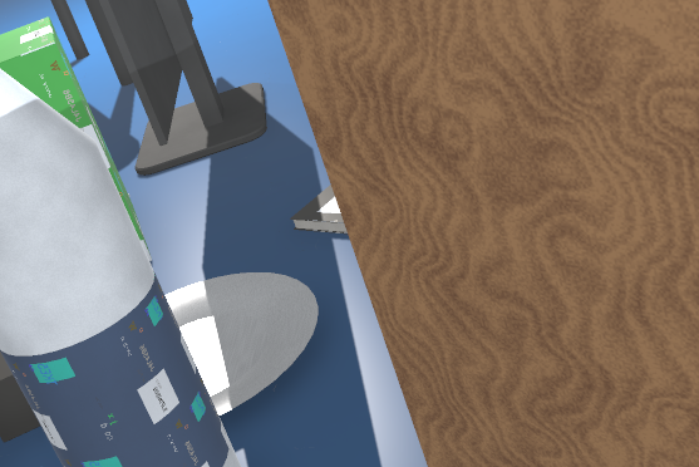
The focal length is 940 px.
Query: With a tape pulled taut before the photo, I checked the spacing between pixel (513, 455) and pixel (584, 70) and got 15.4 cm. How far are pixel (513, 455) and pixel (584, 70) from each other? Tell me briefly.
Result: Using the given value, 15.4 cm.
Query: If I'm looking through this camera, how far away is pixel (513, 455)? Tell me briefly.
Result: The depth is 32.9 cm.
